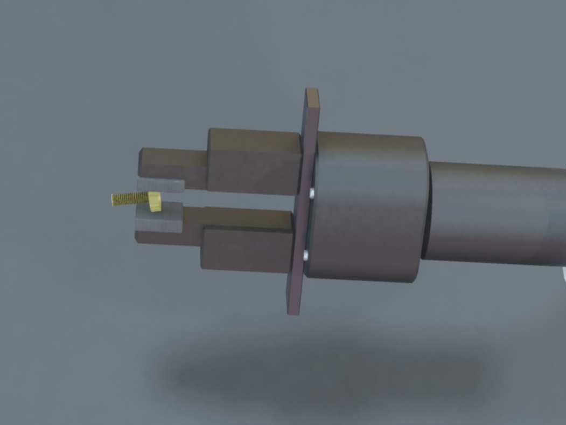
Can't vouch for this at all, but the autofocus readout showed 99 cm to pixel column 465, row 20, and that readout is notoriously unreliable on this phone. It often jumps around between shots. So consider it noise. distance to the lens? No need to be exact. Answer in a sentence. It's about 112 cm away.
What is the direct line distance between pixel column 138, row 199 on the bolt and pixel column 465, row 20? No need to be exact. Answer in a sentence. It comes to 30 cm.
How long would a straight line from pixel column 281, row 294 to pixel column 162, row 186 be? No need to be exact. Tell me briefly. Around 19 cm.
